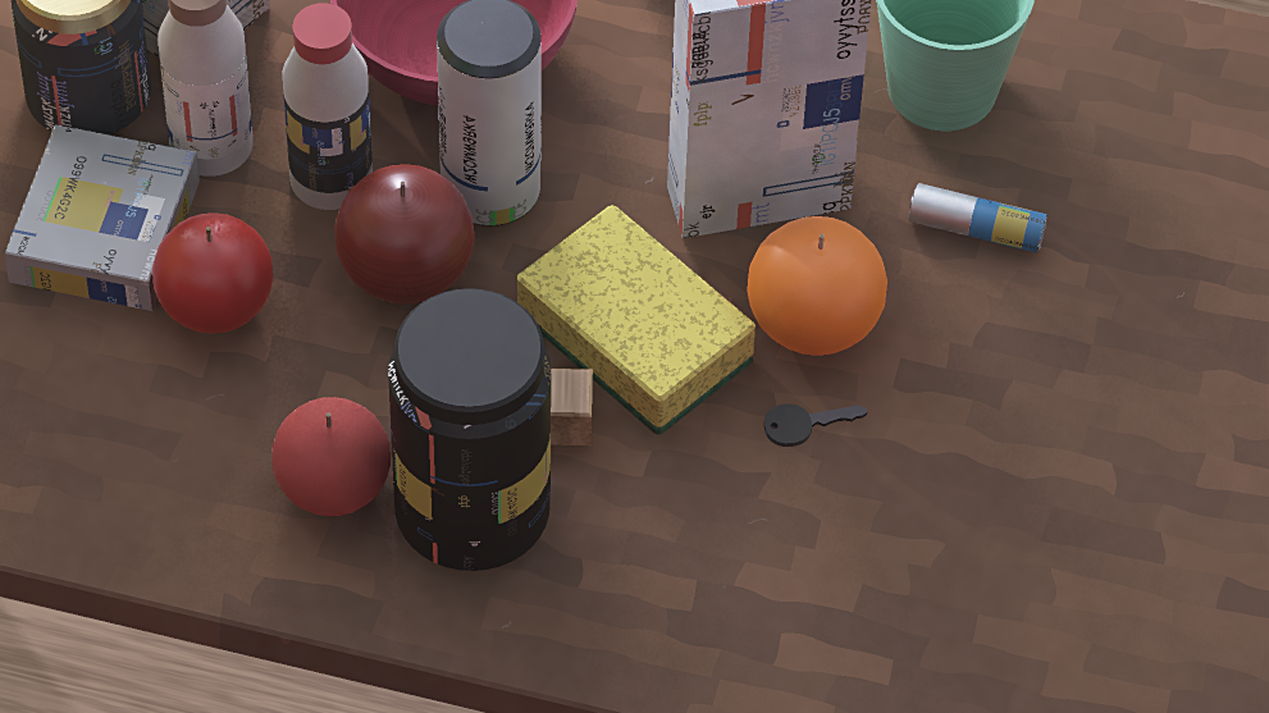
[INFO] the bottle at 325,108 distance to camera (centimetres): 219
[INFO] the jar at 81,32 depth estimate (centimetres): 221
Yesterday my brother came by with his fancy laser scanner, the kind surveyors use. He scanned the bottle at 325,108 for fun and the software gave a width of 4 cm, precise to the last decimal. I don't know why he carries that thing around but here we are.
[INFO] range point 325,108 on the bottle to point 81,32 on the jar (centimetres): 13
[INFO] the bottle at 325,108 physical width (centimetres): 4
